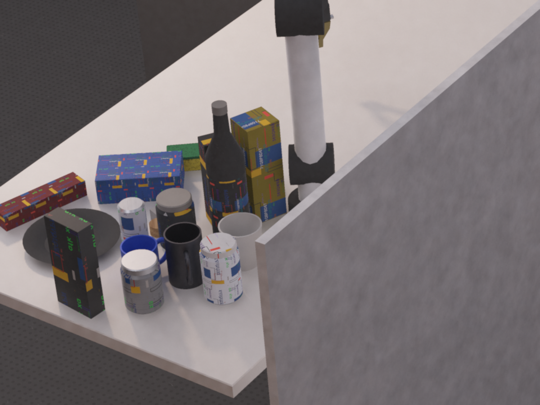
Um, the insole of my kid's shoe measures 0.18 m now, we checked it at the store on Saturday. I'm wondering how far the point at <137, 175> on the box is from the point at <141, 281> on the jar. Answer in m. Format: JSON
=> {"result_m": 0.4}
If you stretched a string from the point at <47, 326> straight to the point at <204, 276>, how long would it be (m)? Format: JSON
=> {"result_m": 1.35}
